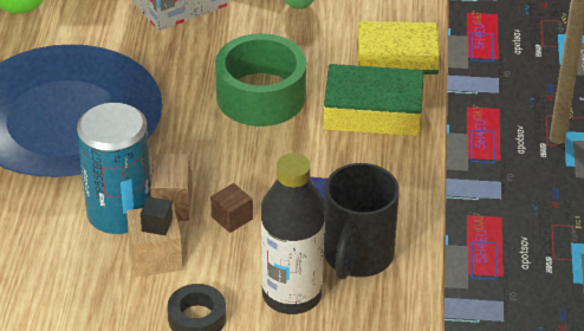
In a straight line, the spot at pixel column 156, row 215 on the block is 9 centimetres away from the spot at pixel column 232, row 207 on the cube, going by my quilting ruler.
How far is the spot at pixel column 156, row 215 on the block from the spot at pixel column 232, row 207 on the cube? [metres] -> 0.09 meters
